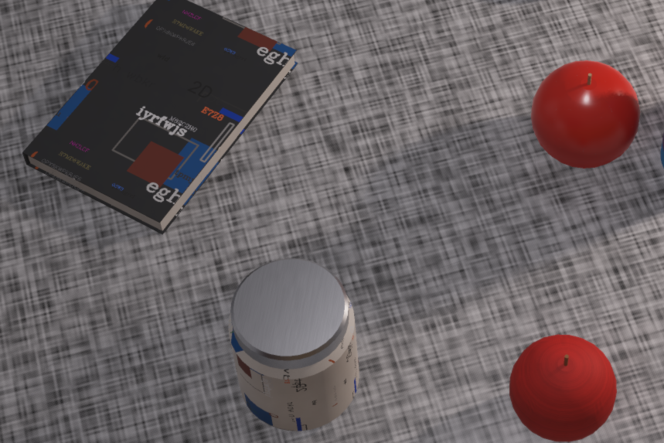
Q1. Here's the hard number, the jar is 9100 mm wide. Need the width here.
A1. I think there's been a mix-up: it looks like 77 mm, not 9100 mm.

